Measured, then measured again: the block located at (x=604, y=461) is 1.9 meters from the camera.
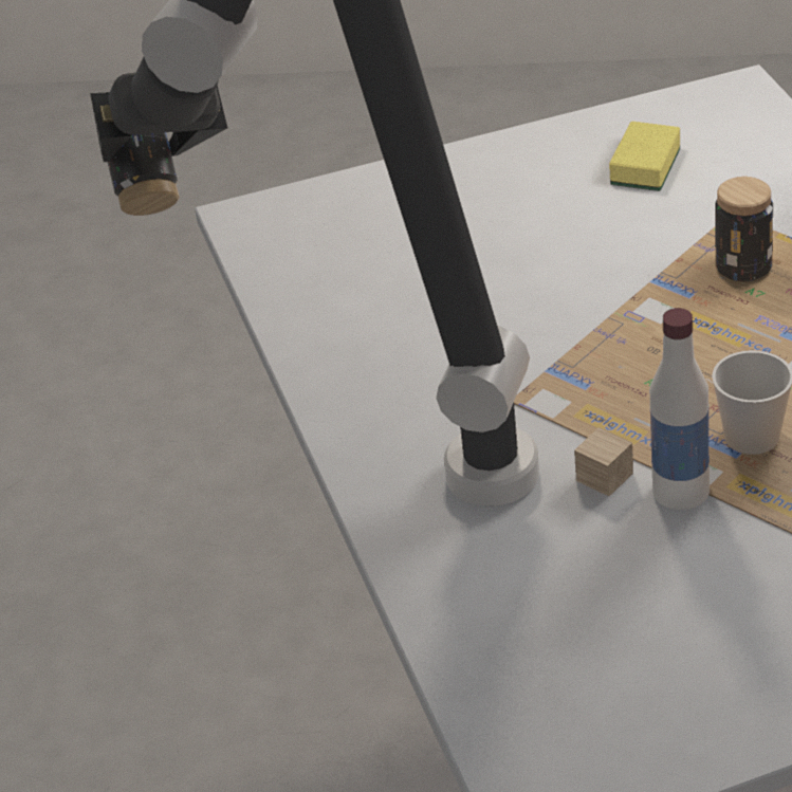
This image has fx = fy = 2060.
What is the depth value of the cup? Approximately 2 meters
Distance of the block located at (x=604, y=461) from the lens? 1.9 meters
